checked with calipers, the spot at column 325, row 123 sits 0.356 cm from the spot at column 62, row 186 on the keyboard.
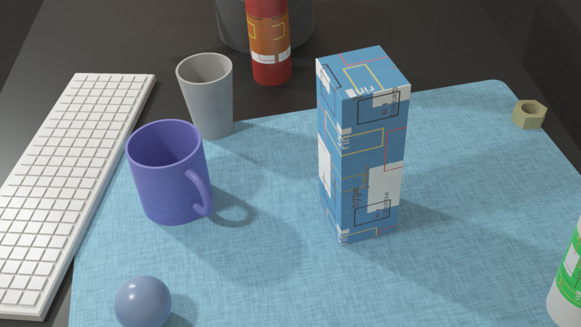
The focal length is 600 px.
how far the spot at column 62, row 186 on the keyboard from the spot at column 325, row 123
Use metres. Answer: Roughly 0.356 meters. The 0.356 cm figure must have the wrong number or unit.
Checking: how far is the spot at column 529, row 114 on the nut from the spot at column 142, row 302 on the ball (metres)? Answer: Straight line: 0.546 meters.
